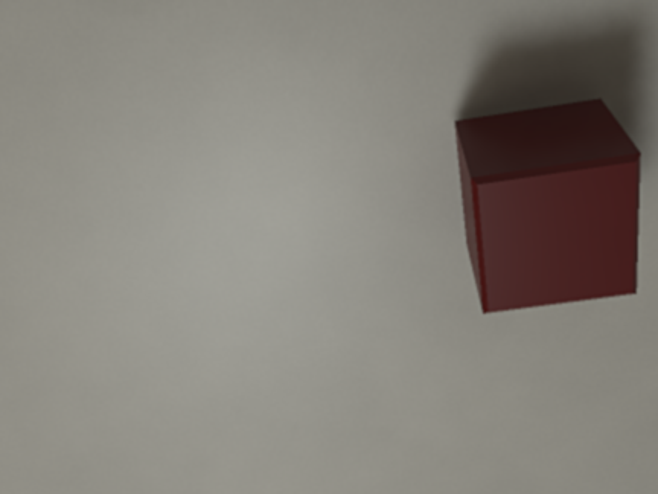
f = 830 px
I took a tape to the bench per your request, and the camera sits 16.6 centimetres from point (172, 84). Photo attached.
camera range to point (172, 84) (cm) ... 16.6
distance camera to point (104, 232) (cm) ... 18.3
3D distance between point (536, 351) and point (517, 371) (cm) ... 0.7
